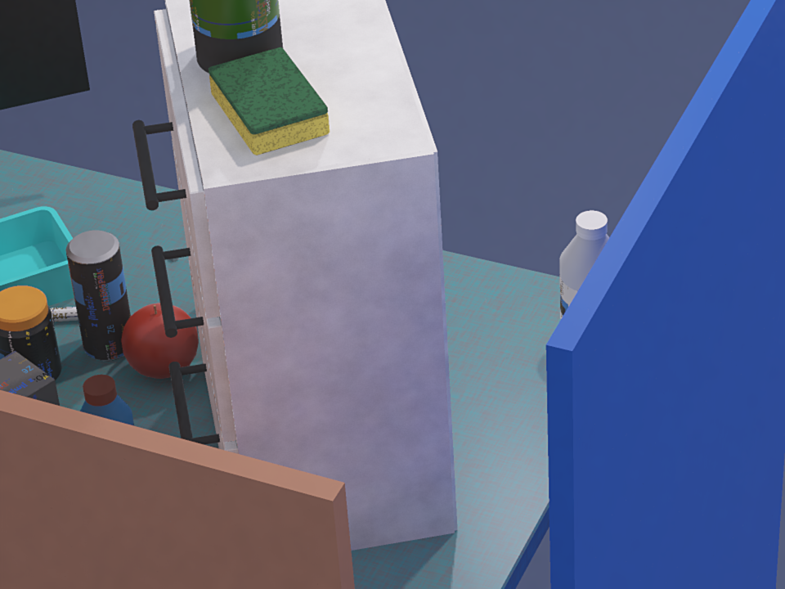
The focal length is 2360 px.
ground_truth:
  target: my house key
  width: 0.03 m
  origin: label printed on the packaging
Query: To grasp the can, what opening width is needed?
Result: 0.05 m, roughly.
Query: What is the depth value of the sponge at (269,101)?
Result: Somewhere near 1.94 m.
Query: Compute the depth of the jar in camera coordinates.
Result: The jar sits about 2.32 m away.
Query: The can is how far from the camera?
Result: That's 2.35 m.
